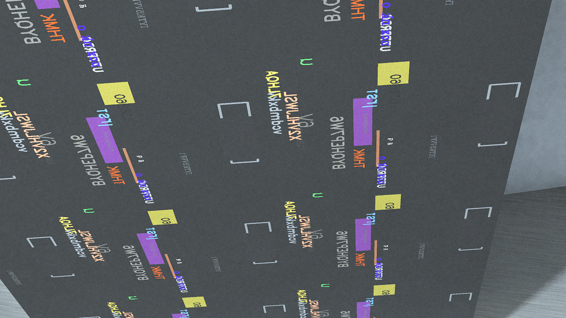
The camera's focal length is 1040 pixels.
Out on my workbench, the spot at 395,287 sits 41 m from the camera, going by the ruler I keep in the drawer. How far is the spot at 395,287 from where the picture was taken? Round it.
I think there's been a mix-up: it looks like 41 cm, not 41 m.
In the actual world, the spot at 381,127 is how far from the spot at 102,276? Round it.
~14 cm
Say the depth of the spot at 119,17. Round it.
~26 cm
